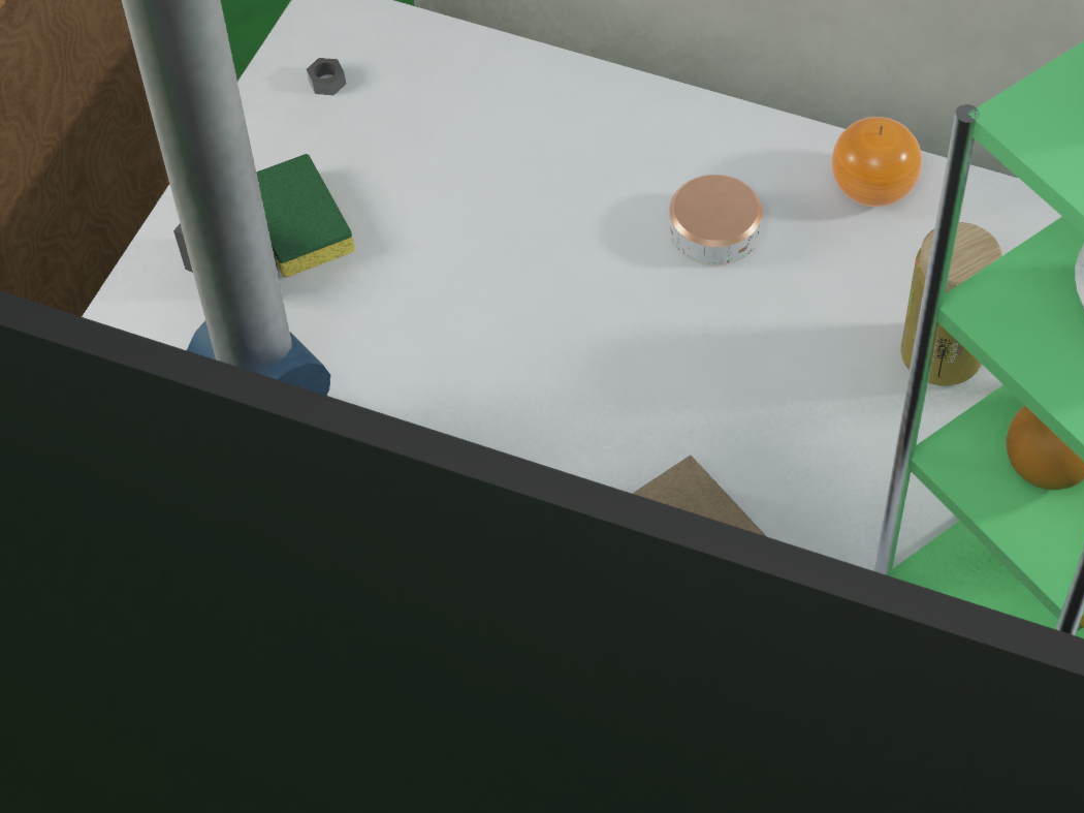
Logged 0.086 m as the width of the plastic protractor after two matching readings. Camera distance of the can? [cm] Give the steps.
Physical size ≈ 8.4 cm
Edge pixels: (669, 220), (761, 220)
Size in pixels = 761 - 669 = 92 px
Focal length ≈ 2080 px
Depth = focal length · physical size / size in pixels = 2080 · 8.4 / 92 = 189.9 cm
